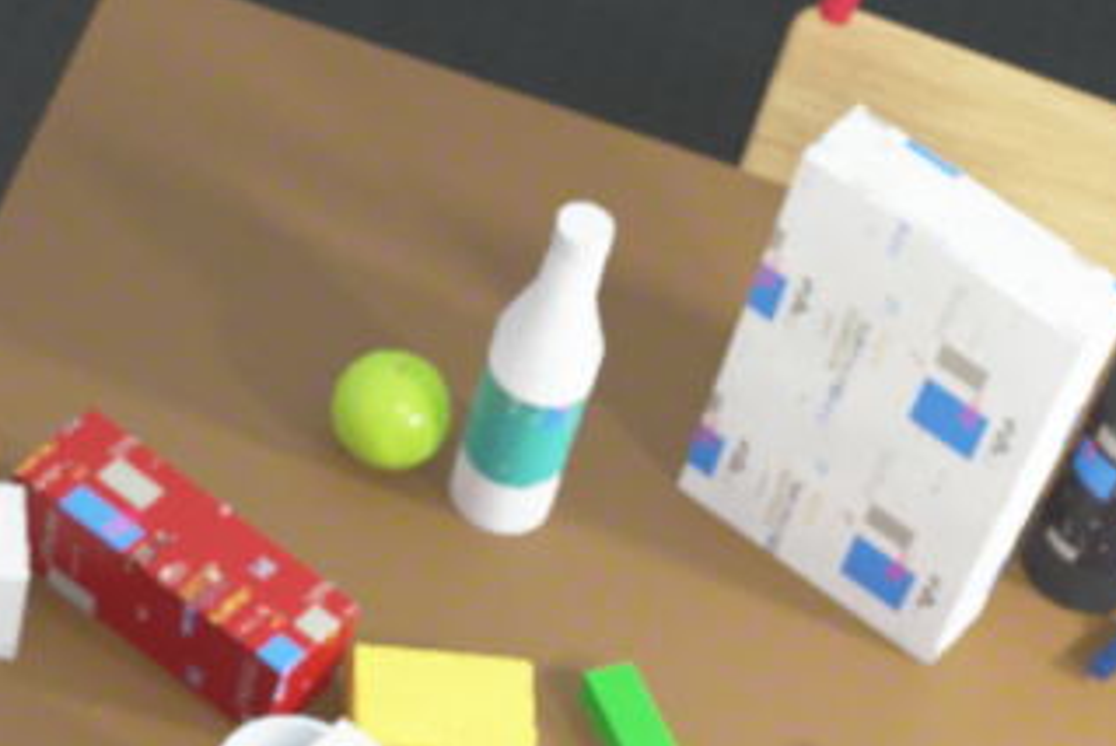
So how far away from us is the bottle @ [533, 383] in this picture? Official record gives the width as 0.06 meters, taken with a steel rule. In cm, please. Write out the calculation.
Physical size ≈ 6.0 cm (given)
Endpoints: (492, 351), (589, 383)
Apparent size = √((589 − 492)² + (383 − 351)²) = 102 px
Focal length ≈ 3690 px
Distance = focal length × physical size ÷ apparent size = 3690 × 6.0 ÷ 102 = 217.1 cm
